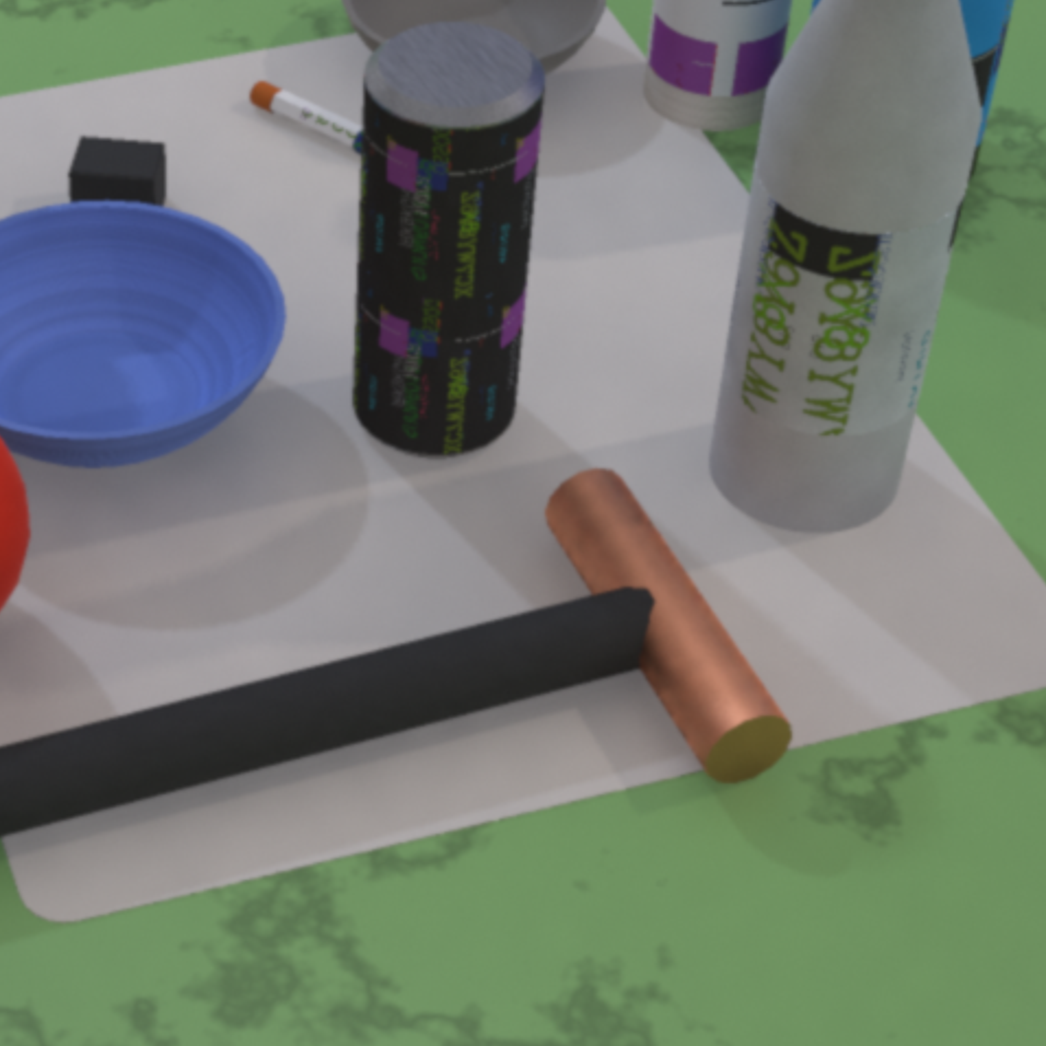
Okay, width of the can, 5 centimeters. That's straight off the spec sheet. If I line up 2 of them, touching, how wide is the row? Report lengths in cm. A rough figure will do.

10 centimeters

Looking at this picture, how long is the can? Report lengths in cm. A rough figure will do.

approx. 13 centimeters

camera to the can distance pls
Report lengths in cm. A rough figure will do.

approx. 79 centimeters

